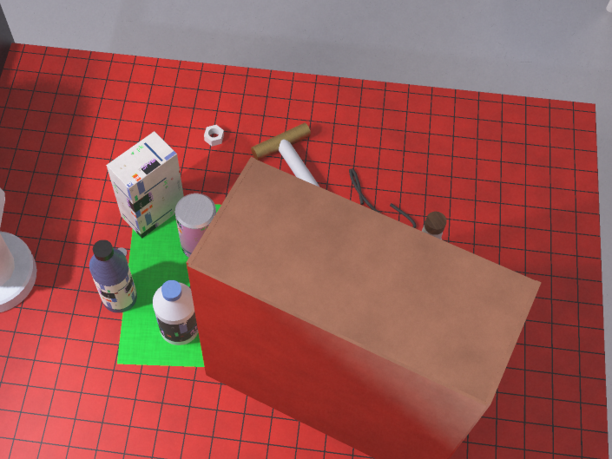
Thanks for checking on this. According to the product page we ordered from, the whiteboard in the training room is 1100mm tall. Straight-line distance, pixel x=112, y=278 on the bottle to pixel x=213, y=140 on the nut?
376mm.
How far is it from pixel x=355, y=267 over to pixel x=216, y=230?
177mm.
